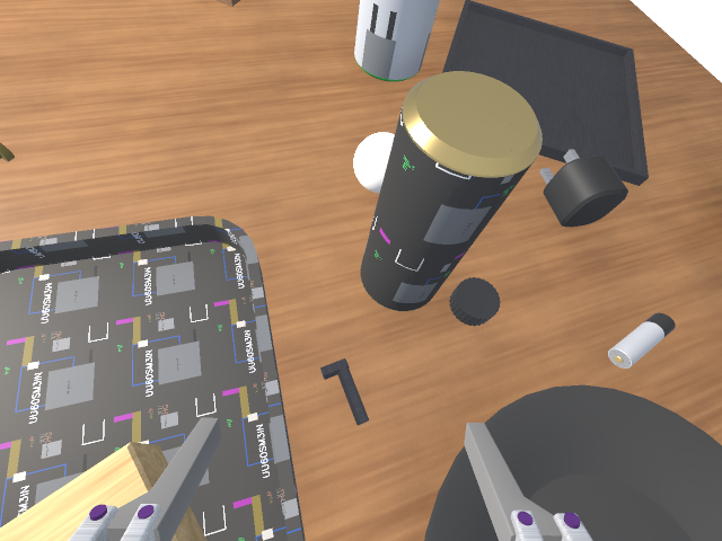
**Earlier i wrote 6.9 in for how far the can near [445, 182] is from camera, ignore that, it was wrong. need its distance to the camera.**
Roughly 5.1 in.

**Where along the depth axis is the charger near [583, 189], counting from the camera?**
Roughly 10.1 in.

